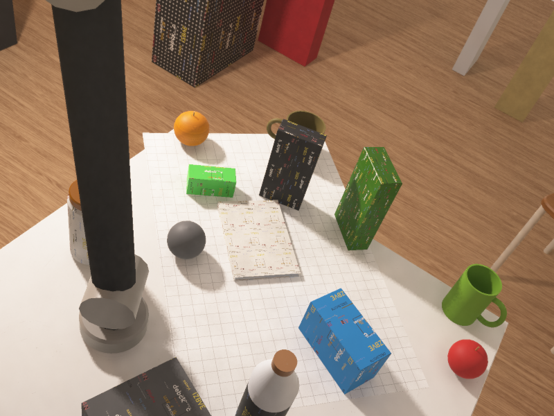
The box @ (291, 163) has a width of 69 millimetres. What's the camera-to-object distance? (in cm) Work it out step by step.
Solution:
Real size = 6.9 cm (from the question)
Edge pixels: (270, 157), (312, 172)
Size in the image = √((312 − 270)² + (172 − 157)²) = 45 px
Focal length ≈ 580 px
Distance from the camera = focal length × real size ÷ size in the image = 580 × 6.9 ÷ 45 = 88.9 cm
